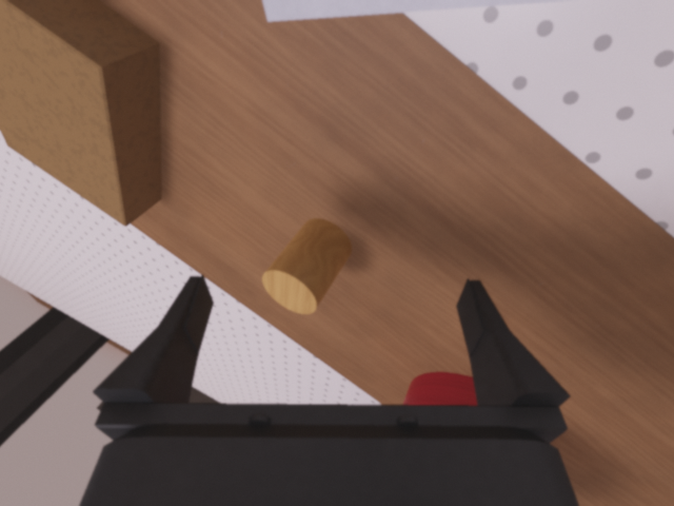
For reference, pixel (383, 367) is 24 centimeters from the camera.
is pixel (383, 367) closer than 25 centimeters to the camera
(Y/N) Y
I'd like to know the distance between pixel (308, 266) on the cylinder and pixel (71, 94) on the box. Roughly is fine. 11 centimeters
